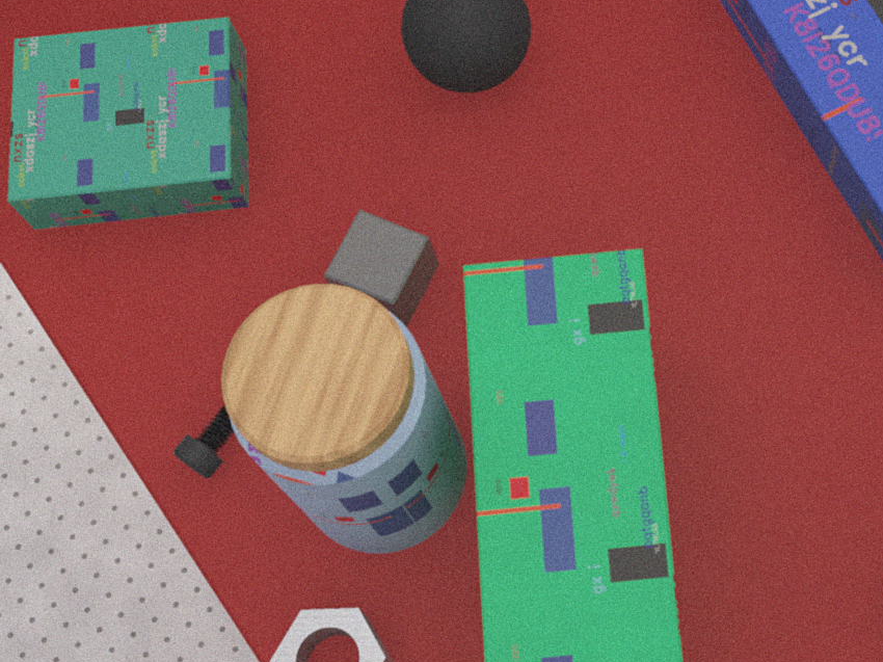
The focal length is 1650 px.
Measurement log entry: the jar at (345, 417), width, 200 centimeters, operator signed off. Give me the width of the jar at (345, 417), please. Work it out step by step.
200 centimeters can't be right, so I'll go by the picture.
Depth ~ 56.6 cm
Endpoints: (258, 464), (432, 376)
Apparent size = sqrt((432 - 258)**2 + (464 - 376)**2) = 195 px
Physical size = depth * apparent size / focal length = 56.6 * 195 / 1650 = 6.7 cm
